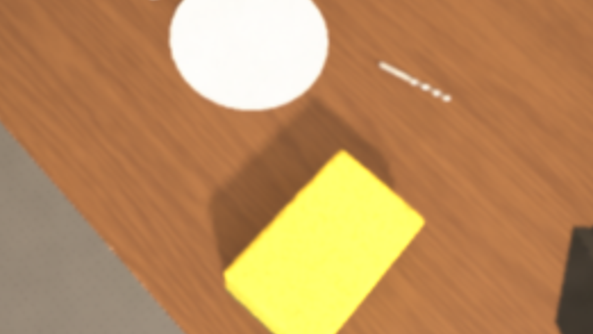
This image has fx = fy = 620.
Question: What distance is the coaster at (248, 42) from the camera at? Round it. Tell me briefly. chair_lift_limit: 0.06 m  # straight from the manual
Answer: I'd say 0.37 m.

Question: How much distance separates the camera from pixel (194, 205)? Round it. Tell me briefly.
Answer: I'd say 0.34 m.

